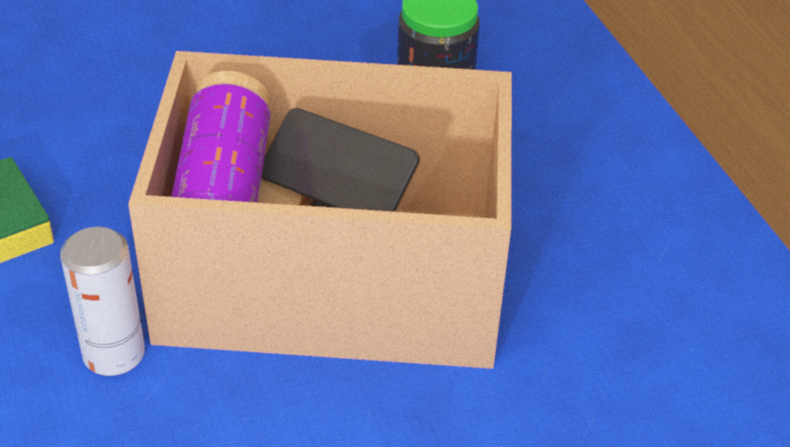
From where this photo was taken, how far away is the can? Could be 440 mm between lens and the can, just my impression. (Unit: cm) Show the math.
Actual size ≈ 5.2 cm
Endpoints: (71, 307), (135, 294)
Size in pixels = √((135 - 71)² + (307 - 294)²) = 65 px
Focal length ≈ 1300 px
Distance = focal length × actual size / size in pixels = 1300 × 5.2 / 65 = 104.0 cm
